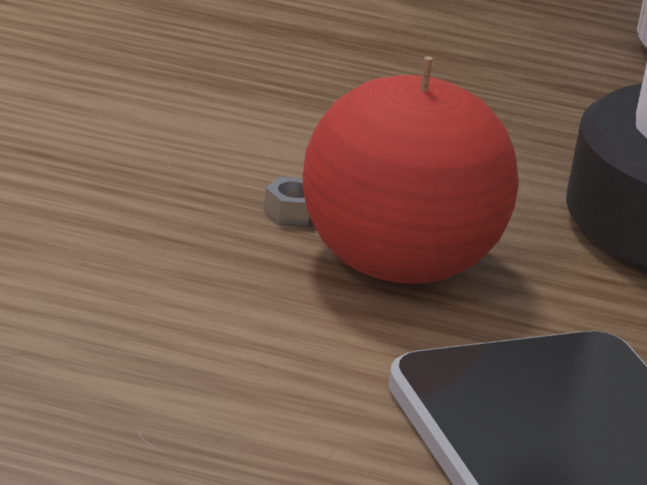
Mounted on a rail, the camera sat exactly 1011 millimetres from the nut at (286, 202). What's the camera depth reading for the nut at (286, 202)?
1011 millimetres

